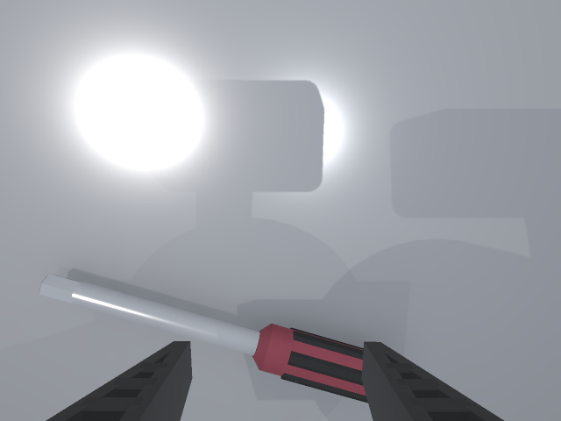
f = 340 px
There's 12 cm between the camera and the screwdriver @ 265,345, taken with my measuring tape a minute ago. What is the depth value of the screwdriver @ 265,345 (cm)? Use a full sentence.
The distance from the camera to the screwdriver @ 265,345 is 12 cm.
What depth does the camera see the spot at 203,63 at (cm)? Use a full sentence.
The camera depth at the spot at 203,63 is 11.5 cm.
